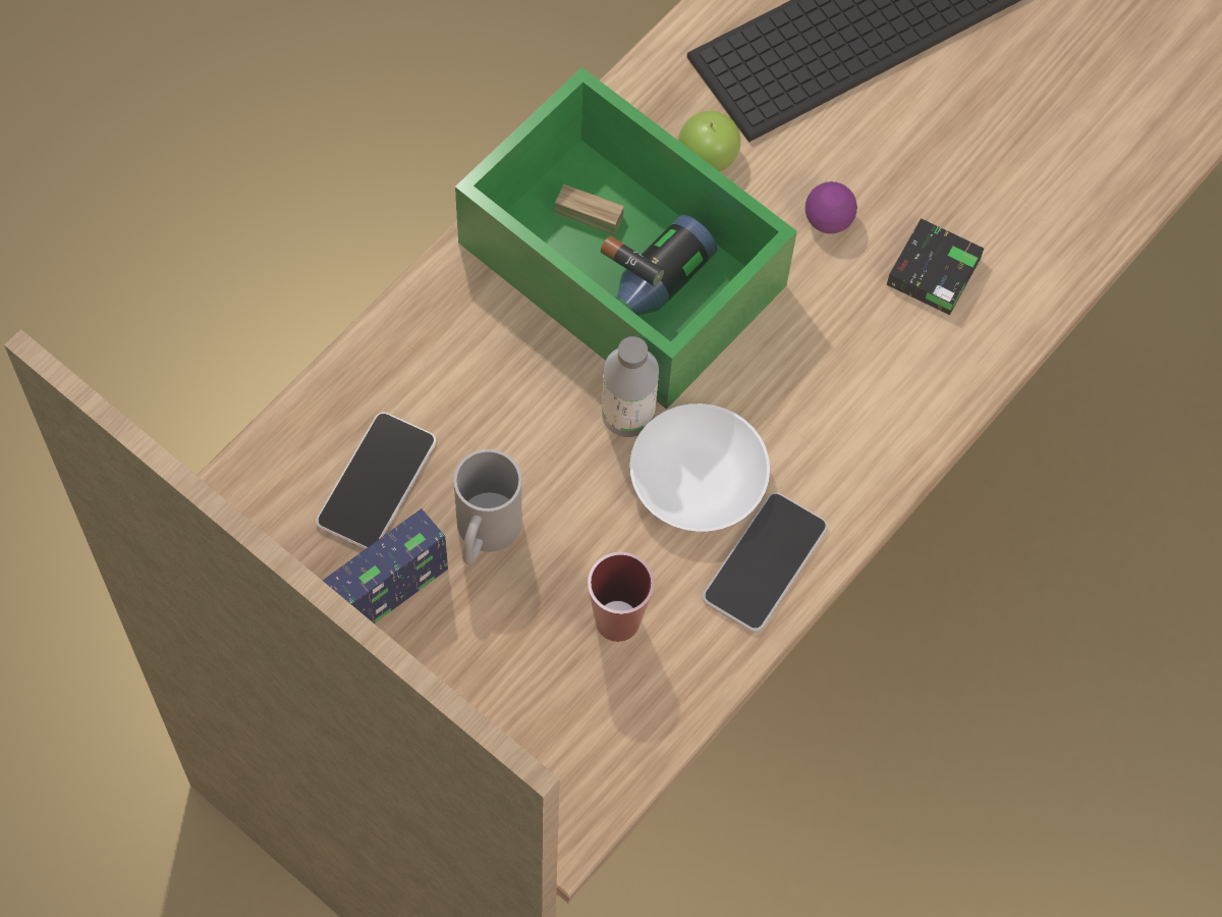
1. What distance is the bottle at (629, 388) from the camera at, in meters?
Roughly 2.56 metres.
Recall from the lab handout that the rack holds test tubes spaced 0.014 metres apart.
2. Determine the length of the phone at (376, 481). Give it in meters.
Roughly 0.15 metres.
